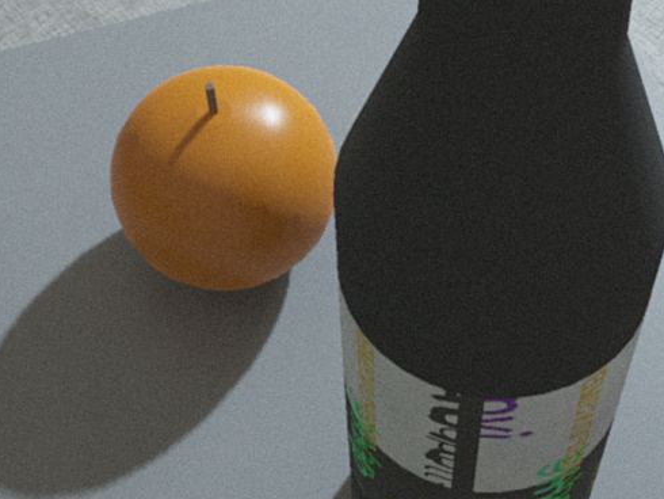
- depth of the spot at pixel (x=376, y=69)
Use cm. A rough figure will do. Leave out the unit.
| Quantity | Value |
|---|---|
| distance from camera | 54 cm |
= 54
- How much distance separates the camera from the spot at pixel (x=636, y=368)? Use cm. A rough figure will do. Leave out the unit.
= 46
